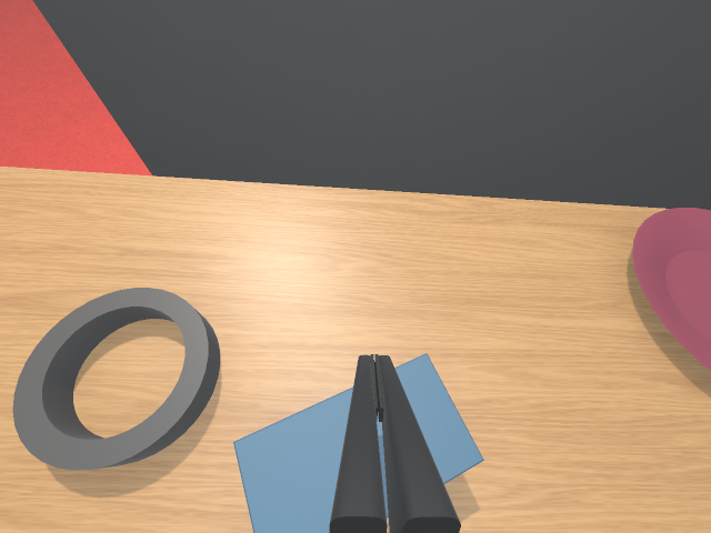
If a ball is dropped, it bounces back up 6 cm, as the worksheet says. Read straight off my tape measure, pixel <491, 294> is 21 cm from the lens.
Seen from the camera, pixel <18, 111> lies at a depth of 114 cm.
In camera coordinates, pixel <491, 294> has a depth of 21 cm.
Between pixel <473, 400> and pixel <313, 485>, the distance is 10 cm.
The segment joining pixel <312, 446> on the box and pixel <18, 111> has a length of 173 cm.
